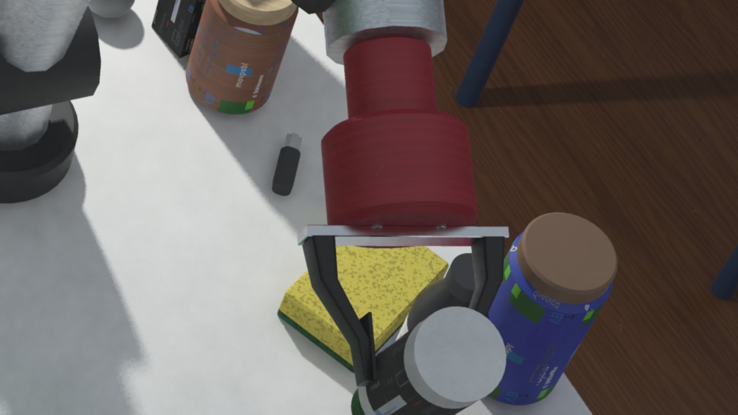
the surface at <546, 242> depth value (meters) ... 1.44
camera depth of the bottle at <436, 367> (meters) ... 1.01
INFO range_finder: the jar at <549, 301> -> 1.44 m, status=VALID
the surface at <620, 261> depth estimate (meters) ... 2.52
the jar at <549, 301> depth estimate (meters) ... 1.44
